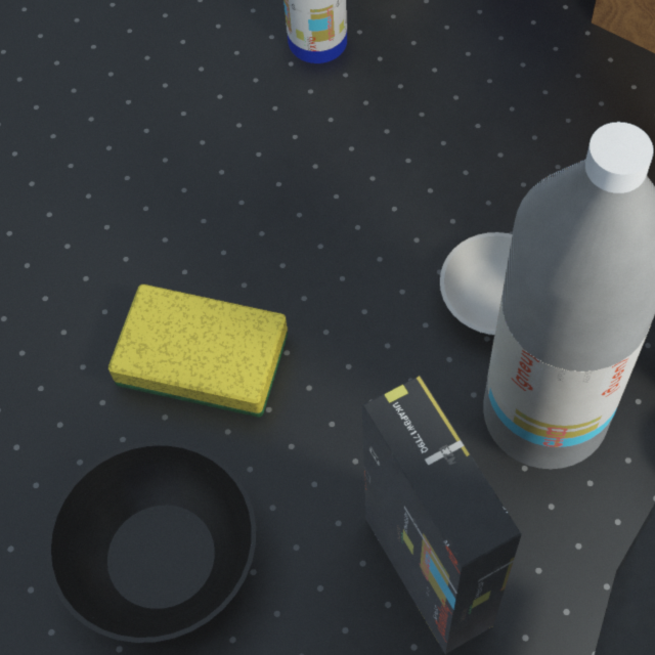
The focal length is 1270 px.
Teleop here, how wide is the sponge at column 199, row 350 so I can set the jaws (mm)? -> I'd estimate 72 millimeters.
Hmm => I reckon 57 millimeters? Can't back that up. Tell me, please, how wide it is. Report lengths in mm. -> My estimate is 72 millimeters.
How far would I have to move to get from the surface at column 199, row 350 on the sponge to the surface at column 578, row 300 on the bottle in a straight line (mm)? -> About 316 millimeters, straight-line.
